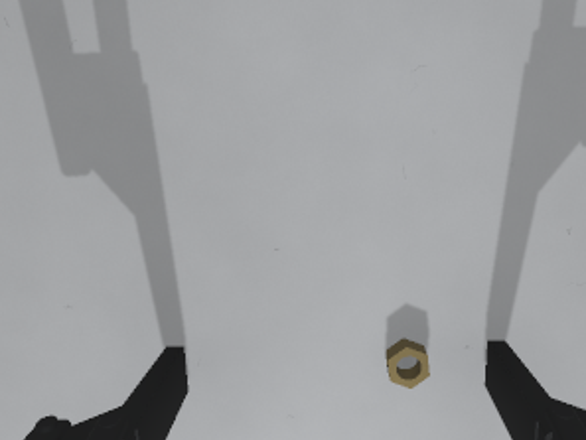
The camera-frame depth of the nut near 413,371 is 167 mm.
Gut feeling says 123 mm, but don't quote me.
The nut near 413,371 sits 167 mm from the camera.
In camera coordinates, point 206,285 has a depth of 168 mm.
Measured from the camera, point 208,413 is 178 mm away.
